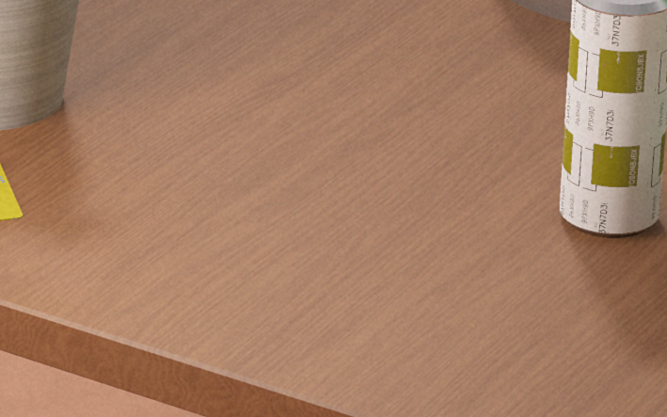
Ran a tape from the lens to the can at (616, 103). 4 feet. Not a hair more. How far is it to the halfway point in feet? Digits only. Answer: 2
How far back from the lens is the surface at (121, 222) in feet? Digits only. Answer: 4.1
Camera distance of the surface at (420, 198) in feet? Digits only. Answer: 4.2
